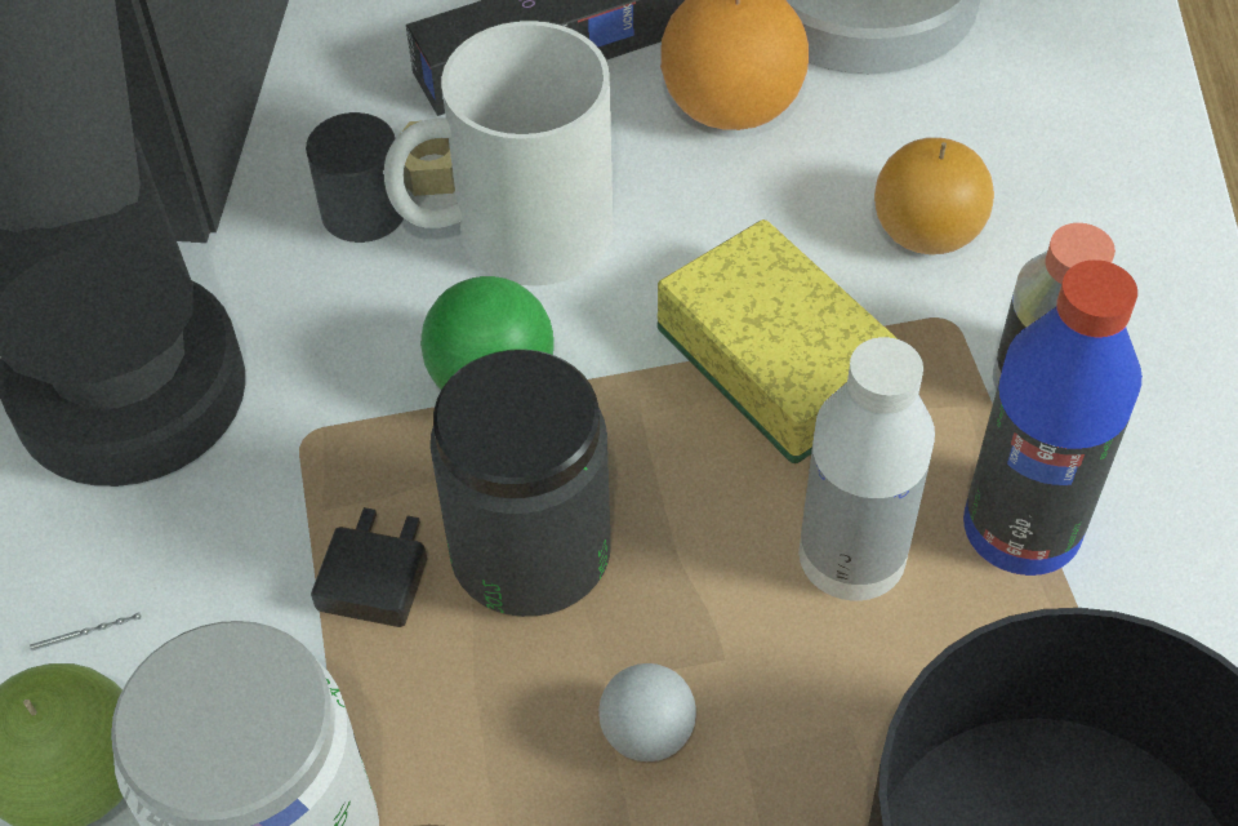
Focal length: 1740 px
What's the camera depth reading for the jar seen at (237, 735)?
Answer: About 25.6 in.
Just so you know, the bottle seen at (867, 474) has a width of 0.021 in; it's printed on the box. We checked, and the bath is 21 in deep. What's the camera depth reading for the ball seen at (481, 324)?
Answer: About 33.1 in.
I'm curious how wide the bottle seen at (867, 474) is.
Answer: I think there's been a mix-up: it looks like 2 in, not 0.021 in.
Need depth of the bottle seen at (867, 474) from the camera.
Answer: About 29 in.
